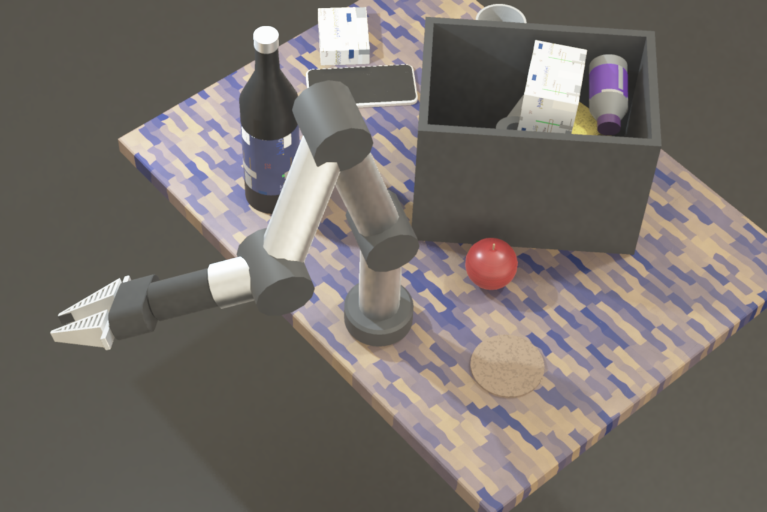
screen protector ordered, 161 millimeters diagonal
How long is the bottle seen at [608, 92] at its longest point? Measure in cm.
11 centimeters

